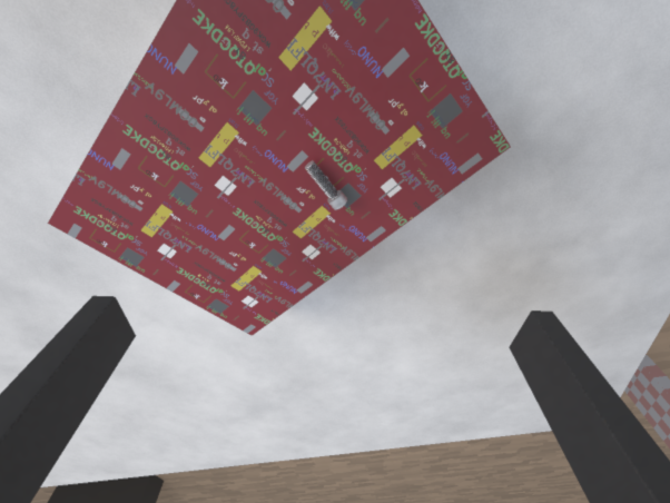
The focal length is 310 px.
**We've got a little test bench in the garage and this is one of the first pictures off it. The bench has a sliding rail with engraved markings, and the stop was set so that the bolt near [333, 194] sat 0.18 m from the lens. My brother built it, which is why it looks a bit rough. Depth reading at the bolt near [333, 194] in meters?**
0.18

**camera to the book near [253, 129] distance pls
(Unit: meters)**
0.165

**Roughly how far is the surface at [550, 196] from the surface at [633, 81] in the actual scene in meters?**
0.081

